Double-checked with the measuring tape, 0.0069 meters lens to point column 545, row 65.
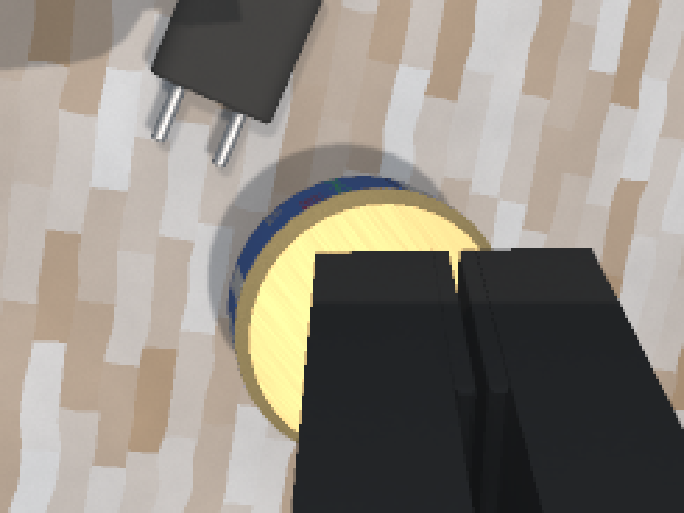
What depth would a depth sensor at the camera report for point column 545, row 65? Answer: That 0.0069 meters doesn't fit this picture. I'd estimate 0.273 meters.
